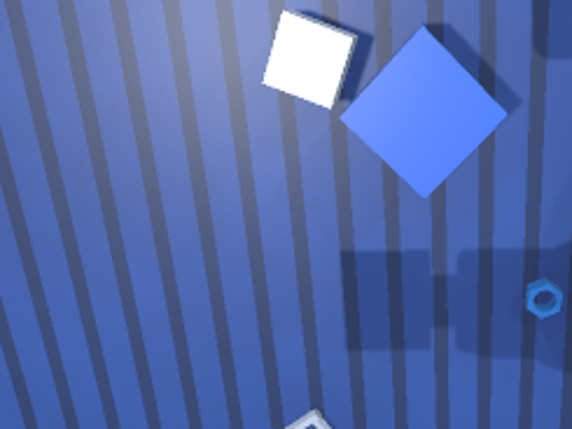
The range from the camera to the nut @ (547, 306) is 24.7 cm.
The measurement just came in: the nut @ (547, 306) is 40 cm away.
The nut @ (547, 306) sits 40 cm from the camera.
